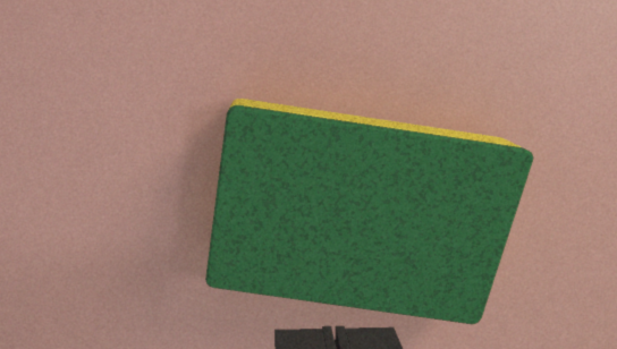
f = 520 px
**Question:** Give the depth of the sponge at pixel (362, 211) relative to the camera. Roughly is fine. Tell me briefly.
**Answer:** About 8 inches from the camera.

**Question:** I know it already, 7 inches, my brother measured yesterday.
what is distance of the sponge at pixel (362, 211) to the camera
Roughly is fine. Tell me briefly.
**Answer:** From what you told me, 7 inches.

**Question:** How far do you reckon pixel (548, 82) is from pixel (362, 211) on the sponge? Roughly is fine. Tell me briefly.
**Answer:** I get 3 inches.

